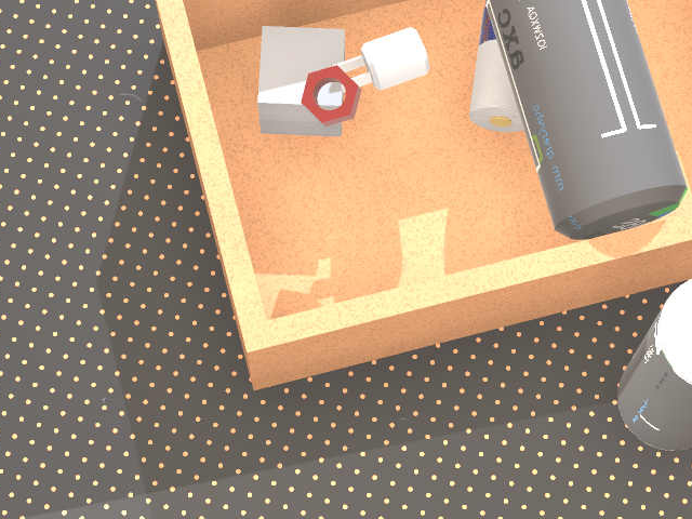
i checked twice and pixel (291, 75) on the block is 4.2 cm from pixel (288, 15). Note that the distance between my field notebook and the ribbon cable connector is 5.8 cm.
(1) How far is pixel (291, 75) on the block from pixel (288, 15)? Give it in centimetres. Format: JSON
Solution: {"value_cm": 4.2}
